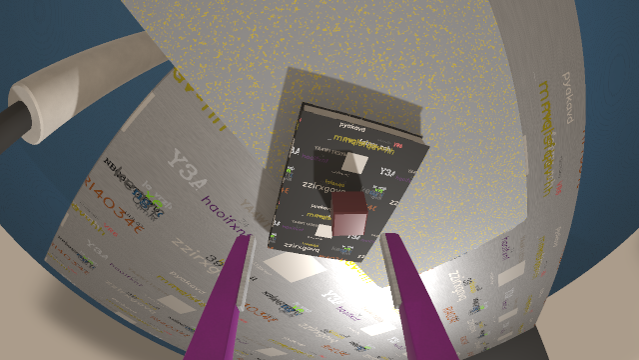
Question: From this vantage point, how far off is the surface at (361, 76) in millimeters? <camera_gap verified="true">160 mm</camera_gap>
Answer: 160 mm

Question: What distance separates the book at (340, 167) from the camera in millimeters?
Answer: About 183 mm

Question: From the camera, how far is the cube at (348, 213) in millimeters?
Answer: About 177 mm

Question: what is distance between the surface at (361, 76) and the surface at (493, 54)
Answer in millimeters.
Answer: About 99 mm

